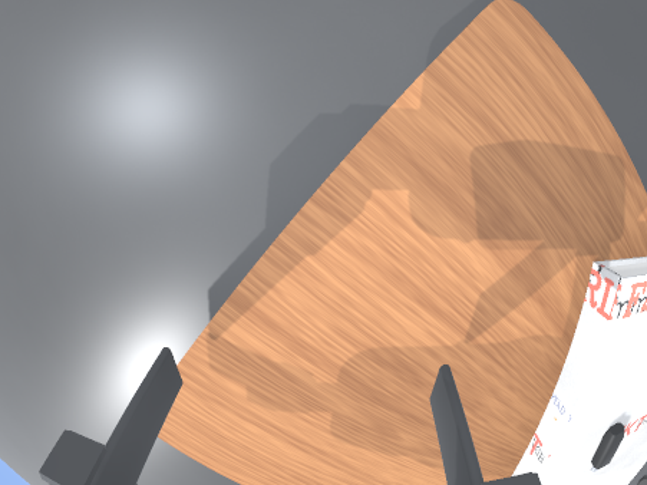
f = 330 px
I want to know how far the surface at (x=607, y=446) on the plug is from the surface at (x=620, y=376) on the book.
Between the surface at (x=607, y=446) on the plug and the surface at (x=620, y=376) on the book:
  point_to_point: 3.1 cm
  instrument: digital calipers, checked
3.1 cm
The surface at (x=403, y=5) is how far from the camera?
About 4.8 cm
